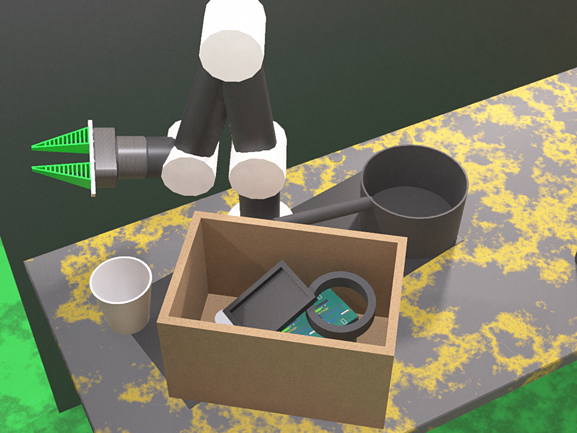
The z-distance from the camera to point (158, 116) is 1.751 metres.
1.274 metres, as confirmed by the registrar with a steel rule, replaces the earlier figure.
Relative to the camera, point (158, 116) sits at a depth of 1.274 metres.
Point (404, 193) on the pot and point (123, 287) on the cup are 0.365 metres apart.
